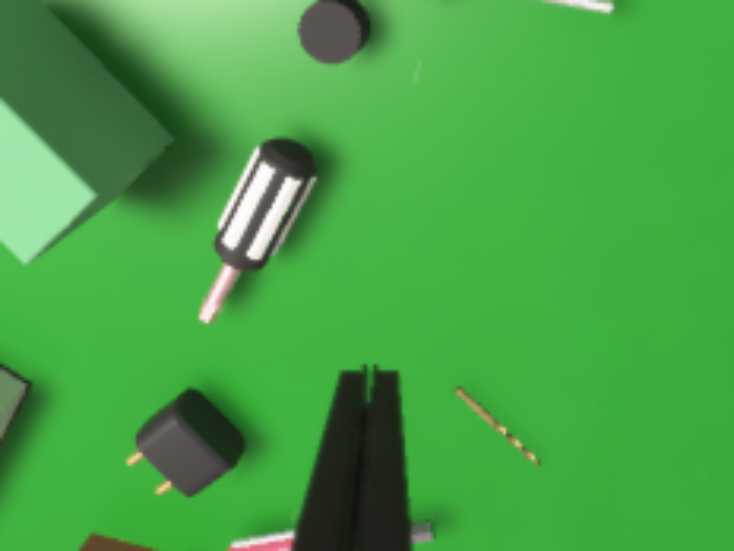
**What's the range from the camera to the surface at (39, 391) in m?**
about 0.469m

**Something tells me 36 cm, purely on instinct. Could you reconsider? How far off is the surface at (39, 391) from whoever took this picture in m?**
about 0.469m

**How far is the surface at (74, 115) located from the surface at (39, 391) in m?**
about 0.167m

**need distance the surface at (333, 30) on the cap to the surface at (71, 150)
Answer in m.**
about 0.101m

